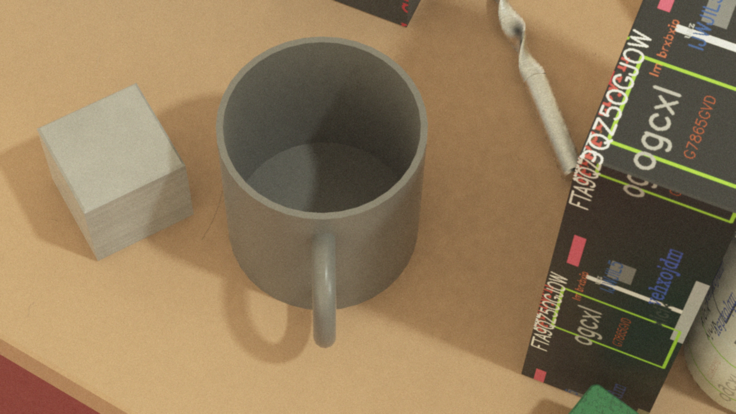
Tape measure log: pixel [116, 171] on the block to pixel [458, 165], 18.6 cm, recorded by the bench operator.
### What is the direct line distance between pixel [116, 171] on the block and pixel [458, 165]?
18.6 cm

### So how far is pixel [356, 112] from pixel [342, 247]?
9.7 cm

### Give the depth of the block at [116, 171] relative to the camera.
81.9 cm

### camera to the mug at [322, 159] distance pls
88.2 cm

